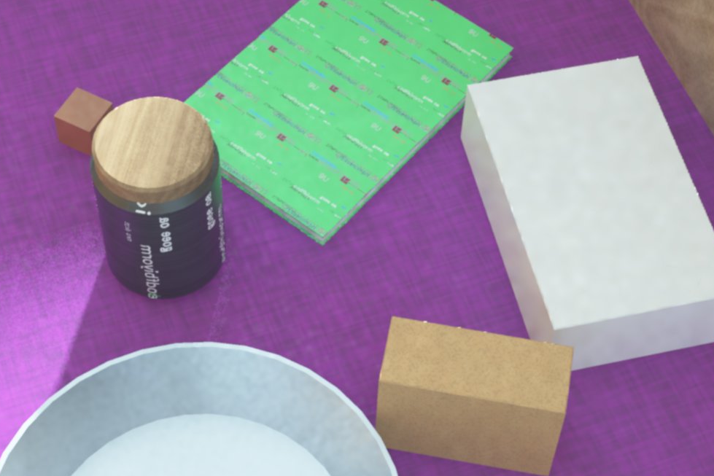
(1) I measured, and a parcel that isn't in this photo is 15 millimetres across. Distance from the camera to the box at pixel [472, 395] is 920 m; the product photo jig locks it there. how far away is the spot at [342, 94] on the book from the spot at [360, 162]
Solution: 60 millimetres
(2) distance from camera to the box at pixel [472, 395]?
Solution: That 920 m doesn't fit this picture. I'd estimate 921 millimetres.
